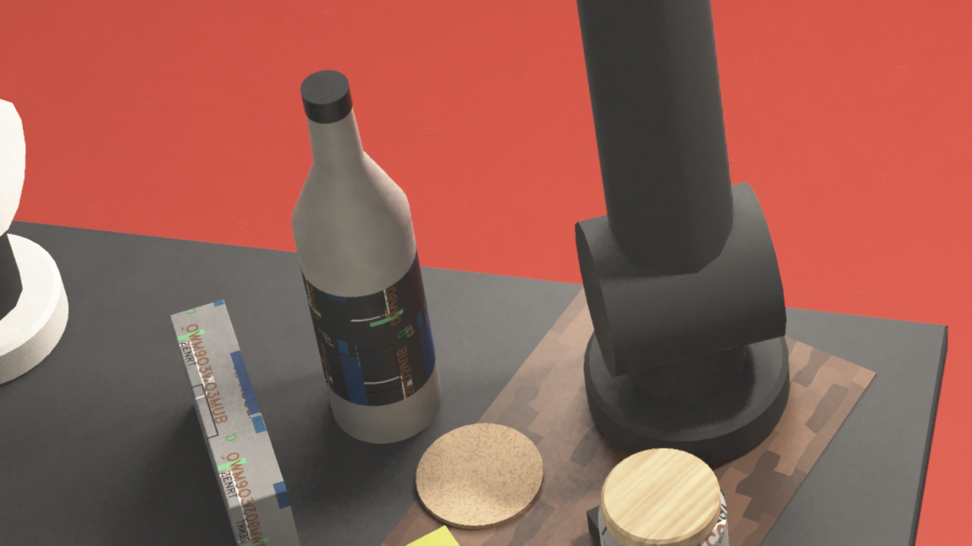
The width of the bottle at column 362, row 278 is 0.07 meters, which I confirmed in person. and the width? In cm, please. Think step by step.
Actual size ≈ 7.0 cm (as stated)
There's nothing to calculate: the width is 7.0 cm.
